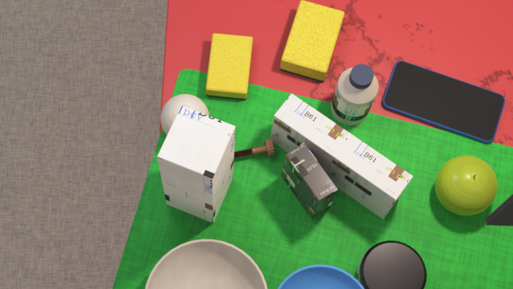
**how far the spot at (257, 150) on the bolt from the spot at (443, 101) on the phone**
272 millimetres.

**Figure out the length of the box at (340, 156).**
187 millimetres.

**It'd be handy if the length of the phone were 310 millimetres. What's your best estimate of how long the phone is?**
160 millimetres.

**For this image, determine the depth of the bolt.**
1162 millimetres.

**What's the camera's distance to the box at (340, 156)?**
1079 millimetres.

